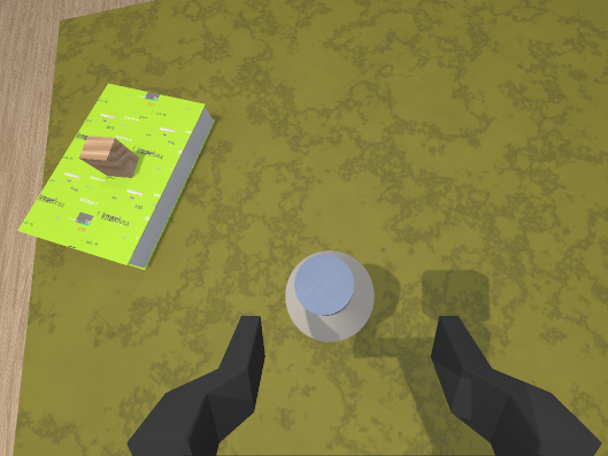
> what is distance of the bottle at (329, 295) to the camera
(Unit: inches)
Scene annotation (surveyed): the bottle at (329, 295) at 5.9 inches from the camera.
Depth: 5.9 inches.
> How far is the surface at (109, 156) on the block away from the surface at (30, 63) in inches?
It comes to 70.9 inches.
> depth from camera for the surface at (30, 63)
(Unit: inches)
Depth: 61.3 inches.
